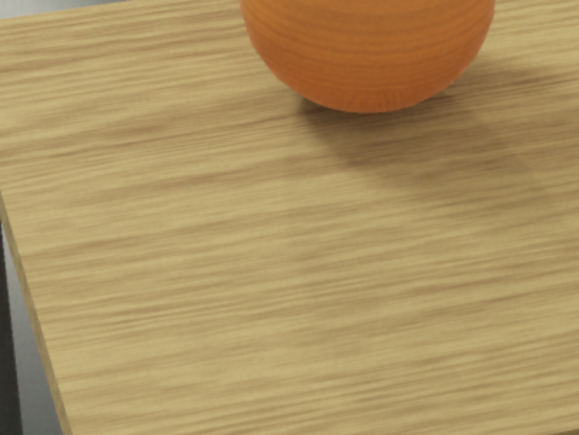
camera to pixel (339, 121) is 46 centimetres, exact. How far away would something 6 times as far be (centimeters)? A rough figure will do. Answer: 276 centimetres
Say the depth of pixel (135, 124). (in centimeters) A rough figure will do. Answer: 46 centimetres
